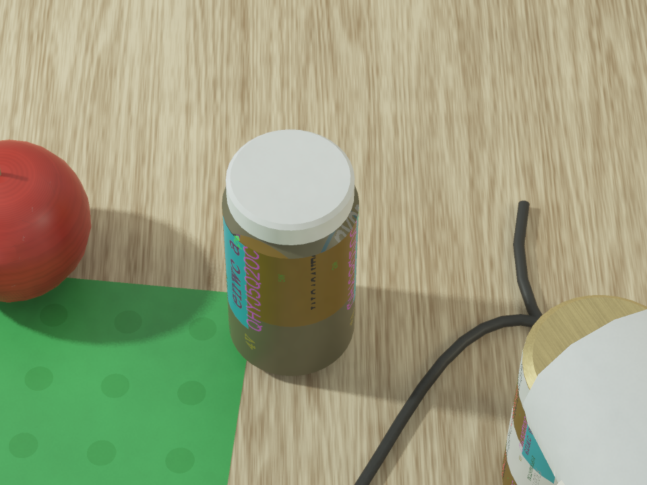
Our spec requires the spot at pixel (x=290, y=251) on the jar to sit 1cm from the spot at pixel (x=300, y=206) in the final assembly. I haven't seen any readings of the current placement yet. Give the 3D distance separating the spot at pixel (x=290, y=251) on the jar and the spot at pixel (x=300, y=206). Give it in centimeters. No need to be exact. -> A straight line from the spot at pixel (x=290, y=251) on the jar to the spot at pixel (x=300, y=206) would be 2cm long.
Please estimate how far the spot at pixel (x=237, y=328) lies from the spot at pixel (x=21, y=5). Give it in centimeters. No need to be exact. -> In the real scene, the spot at pixel (x=237, y=328) and the spot at pixel (x=21, y=5) are separated by 28cm, point to point.
